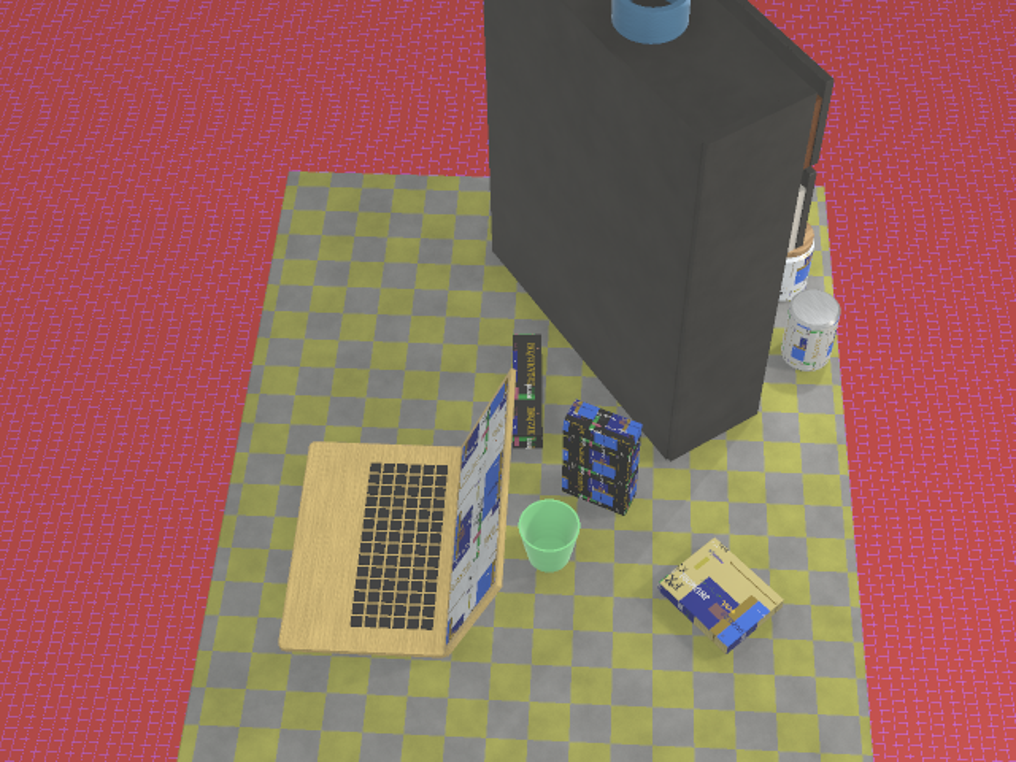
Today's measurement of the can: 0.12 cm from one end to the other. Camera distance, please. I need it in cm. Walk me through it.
0.12 cm can't be right, so I'll go by the picture.
True size ≈ 12.3 cm
Edge pixels: (802, 370), (818, 291)
Apparent size = √((818 − 802)² + (370 − 291)²) = 81 px
Focal length ≈ 1610 px
Distance from the camera = focal length × true size ÷ apparent size = 1610 × 12.3 ÷ 81 = 244.5 cm
